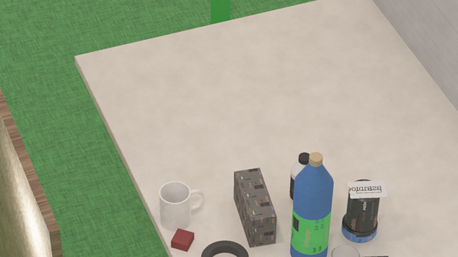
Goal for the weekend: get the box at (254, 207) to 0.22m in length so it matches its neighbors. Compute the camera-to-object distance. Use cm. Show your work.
True size ≈ 18.9 cm
Endpoints: (243, 170), (267, 244)
Size in pixels = √((267 − 243)² + (244 − 170)²) = 78 px
Focal length ≈ 1300 px
Distance = focal length × true size / size in pixels = 1300 × 18.9 / 78 = 315.0 cm
